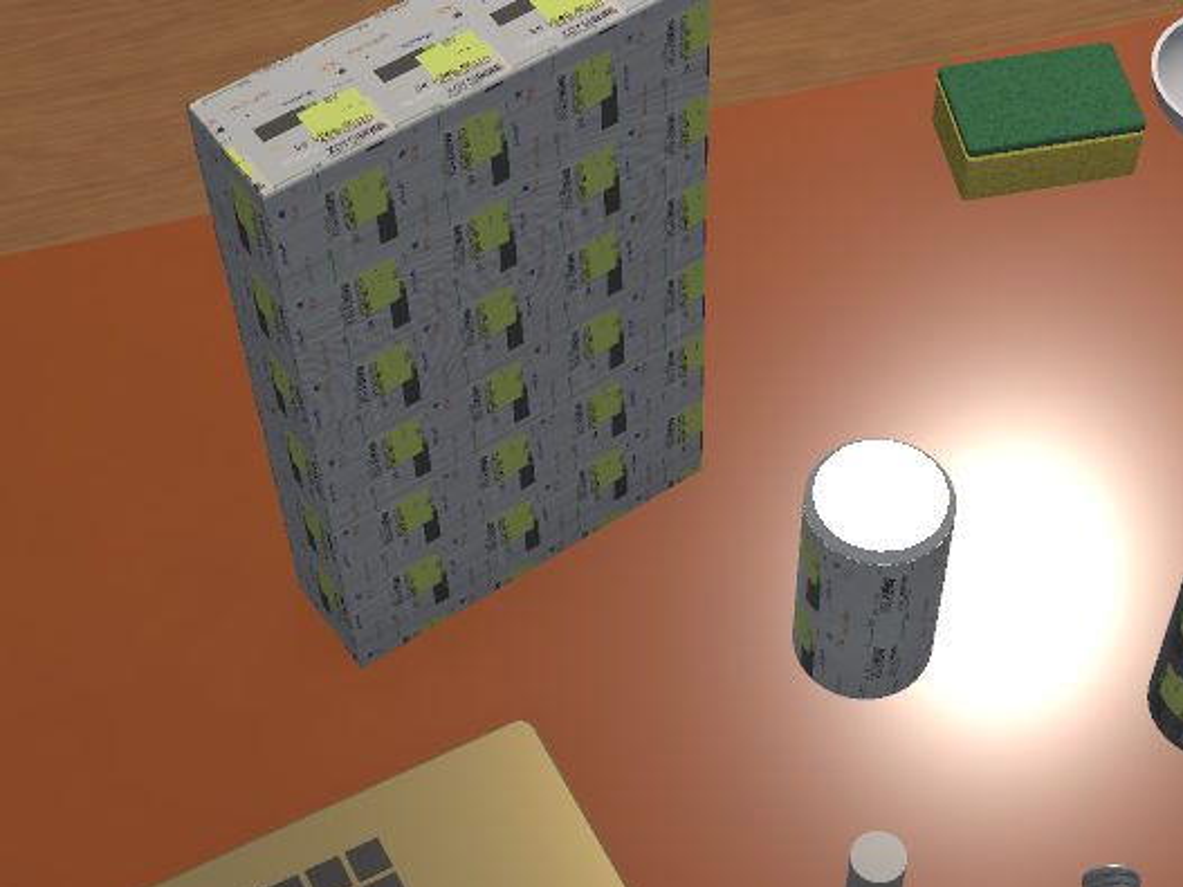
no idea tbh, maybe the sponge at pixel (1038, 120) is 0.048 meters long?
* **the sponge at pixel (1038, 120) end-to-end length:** 0.105 meters
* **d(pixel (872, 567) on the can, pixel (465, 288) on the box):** 0.208 meters
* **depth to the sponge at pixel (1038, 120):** 1.263 meters
